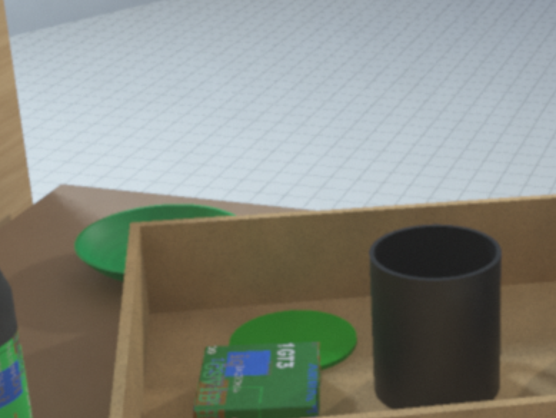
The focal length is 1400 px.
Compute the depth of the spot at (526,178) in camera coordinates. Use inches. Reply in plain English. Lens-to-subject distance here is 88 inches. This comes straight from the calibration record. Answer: The range from the camera to the spot at (526,178) is 88 inches.
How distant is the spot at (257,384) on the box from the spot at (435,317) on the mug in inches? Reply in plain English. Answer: The 3D distance between the spot at (435,317) on the mug and the spot at (257,384) on the box comes to 3.7 inches.
